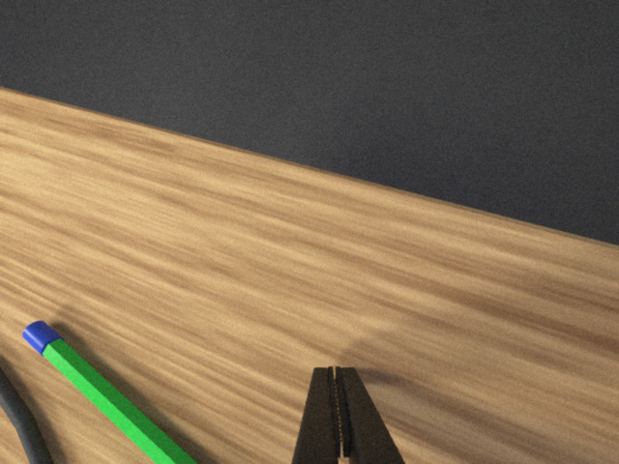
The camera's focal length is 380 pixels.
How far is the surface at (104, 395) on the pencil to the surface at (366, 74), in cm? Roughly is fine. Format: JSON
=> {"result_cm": 105}
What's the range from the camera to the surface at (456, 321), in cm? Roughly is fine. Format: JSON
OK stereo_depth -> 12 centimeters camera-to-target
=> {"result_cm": 12}
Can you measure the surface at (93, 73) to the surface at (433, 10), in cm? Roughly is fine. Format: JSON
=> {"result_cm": 110}
